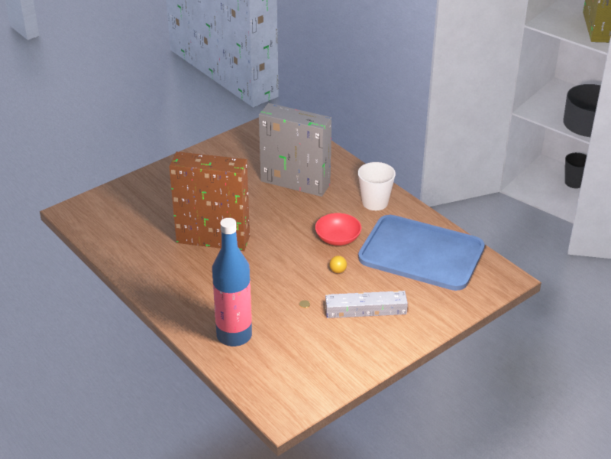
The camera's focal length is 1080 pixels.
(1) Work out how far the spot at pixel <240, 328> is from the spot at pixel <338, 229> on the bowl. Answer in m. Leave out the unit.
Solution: 0.44
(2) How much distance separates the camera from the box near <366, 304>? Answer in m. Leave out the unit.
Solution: 2.31
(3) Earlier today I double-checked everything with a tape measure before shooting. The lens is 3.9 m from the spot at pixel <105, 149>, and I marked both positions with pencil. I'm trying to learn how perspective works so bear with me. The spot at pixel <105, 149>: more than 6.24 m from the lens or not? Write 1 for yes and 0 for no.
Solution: 0
